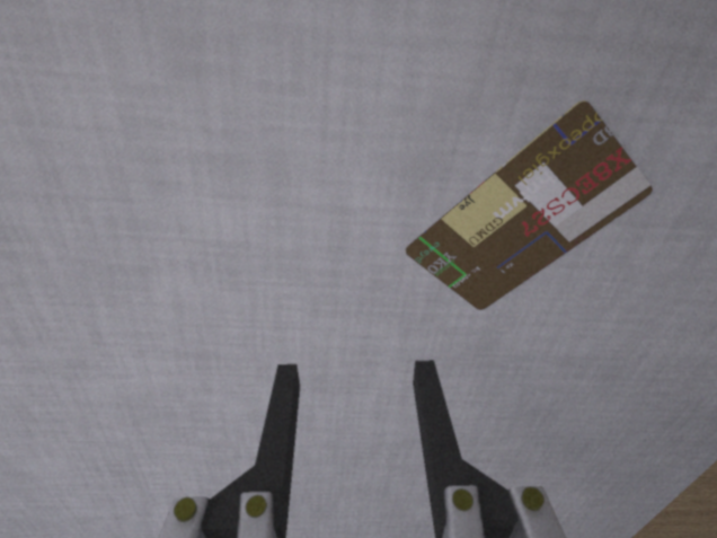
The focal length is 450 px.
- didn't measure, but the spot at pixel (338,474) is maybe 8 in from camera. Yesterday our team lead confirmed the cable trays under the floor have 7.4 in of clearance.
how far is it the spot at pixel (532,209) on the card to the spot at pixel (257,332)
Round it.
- 5 in.
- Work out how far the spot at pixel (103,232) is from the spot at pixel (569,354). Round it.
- 9 in.
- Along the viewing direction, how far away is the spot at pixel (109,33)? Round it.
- 5 in.
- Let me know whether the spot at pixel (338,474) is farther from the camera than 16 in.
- No.
